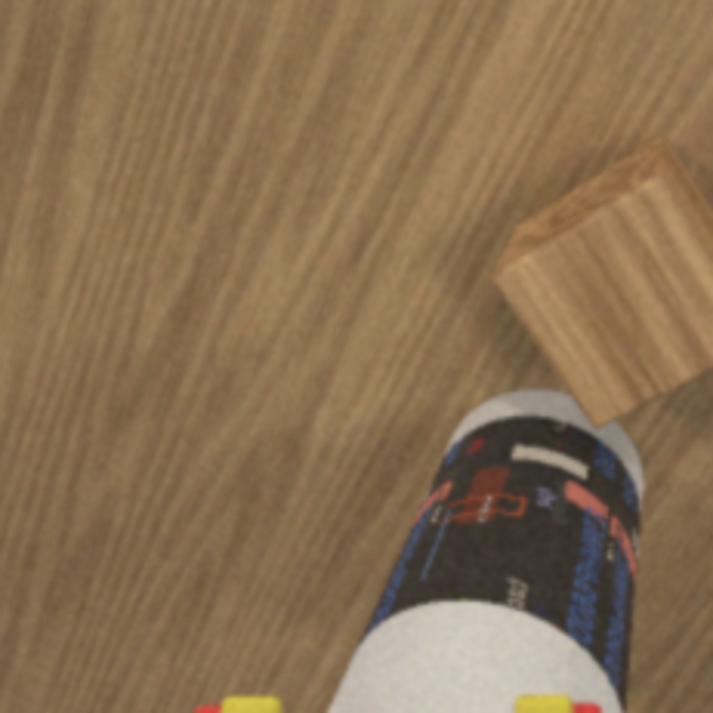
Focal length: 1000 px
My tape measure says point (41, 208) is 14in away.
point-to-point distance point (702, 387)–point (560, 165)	3in
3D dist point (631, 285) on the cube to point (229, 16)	6in
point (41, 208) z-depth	14in
